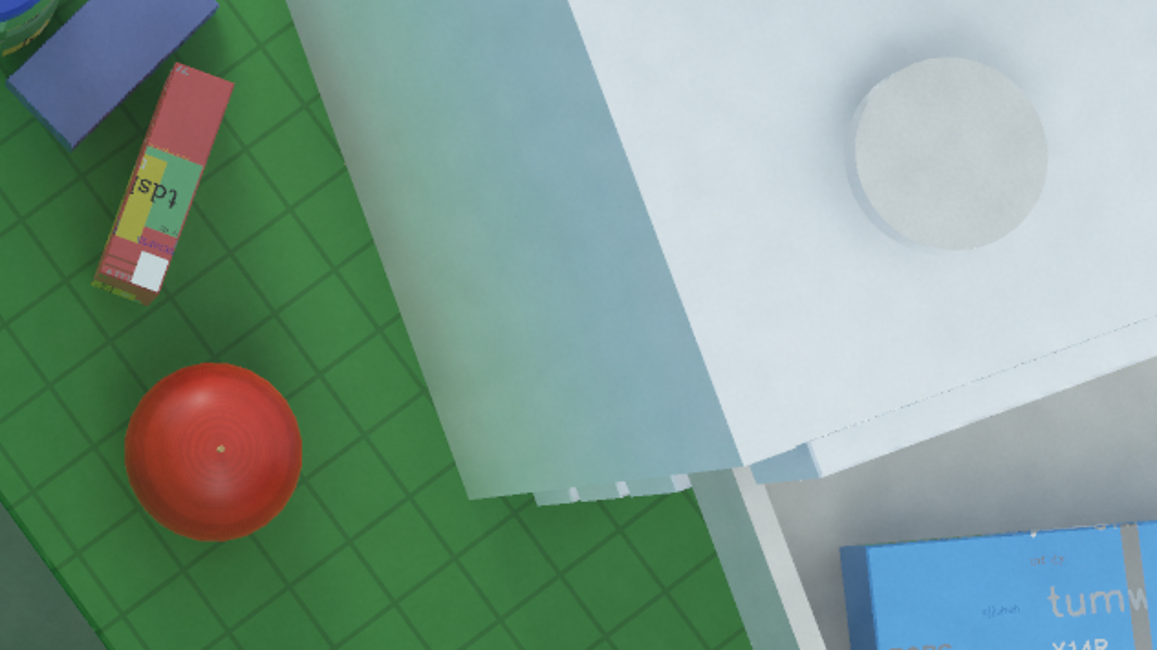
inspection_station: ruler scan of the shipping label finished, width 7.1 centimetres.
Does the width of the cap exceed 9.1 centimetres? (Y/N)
N.
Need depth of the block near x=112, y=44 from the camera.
164.4 centimetres, roughly.
